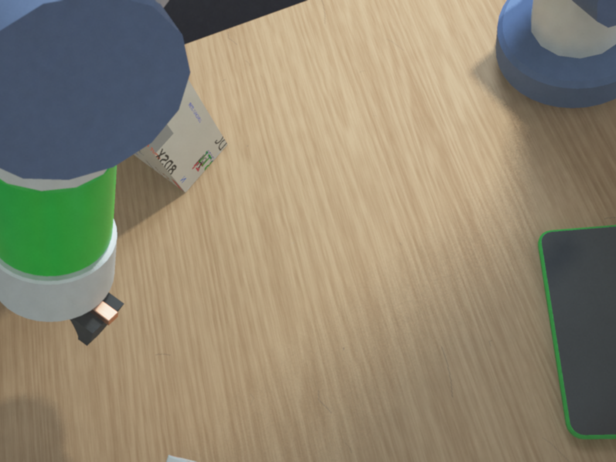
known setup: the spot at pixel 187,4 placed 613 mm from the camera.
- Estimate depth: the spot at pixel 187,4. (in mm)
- Depth: 613 mm.
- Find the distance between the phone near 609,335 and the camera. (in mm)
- The depth is 355 mm.
